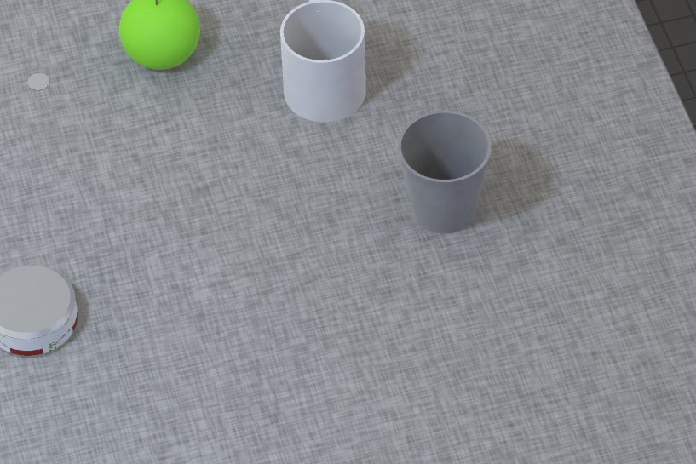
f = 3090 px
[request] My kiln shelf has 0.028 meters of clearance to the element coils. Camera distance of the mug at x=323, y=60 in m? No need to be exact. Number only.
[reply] 3
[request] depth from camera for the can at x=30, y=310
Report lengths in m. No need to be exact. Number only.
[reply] 2.8
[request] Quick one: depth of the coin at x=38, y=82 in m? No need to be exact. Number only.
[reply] 3
